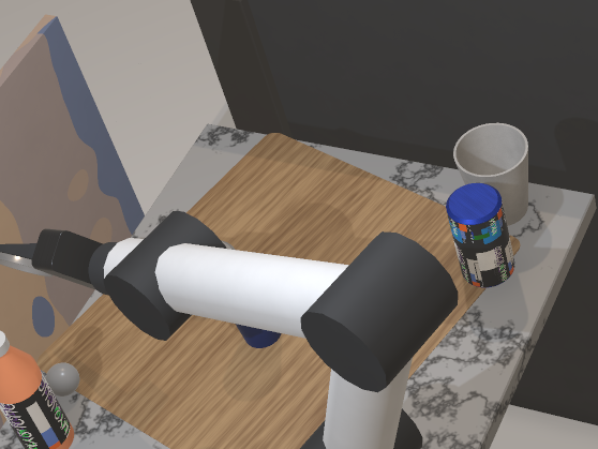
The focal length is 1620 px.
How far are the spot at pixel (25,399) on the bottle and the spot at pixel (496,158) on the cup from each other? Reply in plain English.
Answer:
Around 0.64 metres, point to point.
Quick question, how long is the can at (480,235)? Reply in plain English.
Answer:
Around 0.13 metres long.
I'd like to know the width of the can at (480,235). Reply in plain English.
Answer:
Approximately 0.06 metres.
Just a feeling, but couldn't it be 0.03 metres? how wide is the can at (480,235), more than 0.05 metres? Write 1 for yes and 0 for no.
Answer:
1
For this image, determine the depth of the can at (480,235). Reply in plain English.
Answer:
I'd say 1.89 metres.
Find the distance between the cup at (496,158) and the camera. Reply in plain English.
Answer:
Around 2.03 metres.
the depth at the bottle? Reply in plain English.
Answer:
Somewhere near 1.81 metres.
